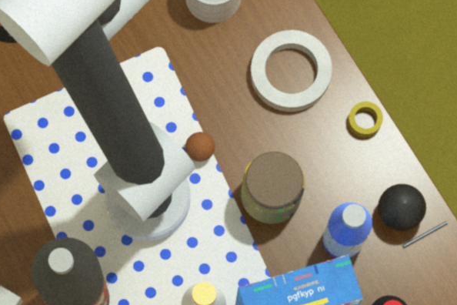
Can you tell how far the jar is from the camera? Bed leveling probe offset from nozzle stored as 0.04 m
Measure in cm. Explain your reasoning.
True size ≈ 8.4 cm
Opposite edges: (243, 177), (301, 197)
Size in pixels = √((301 - 243)² + (197 - 177)²) = 61 px
Focal length ≈ 1580 px
Distance = focal length · true size / size in pixels = 1580 · 8.4 / 61 = 217.6 cm
